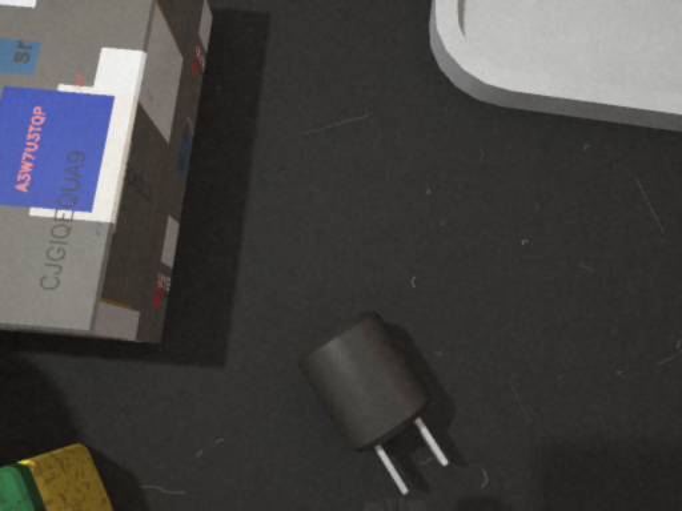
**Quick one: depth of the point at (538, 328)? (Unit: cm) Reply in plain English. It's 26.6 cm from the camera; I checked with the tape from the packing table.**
Seen from the camera, the point at (538, 328) lies at a depth of 26.6 centimetres.

